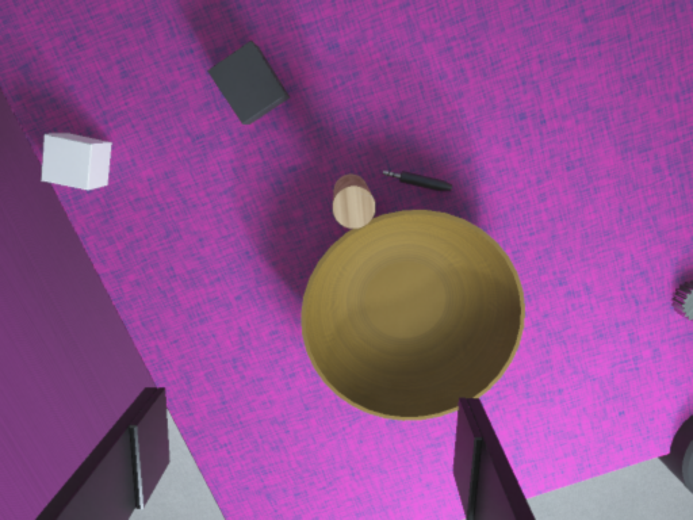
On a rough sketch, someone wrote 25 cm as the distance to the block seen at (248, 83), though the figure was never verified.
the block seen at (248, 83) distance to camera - 32.7 cm
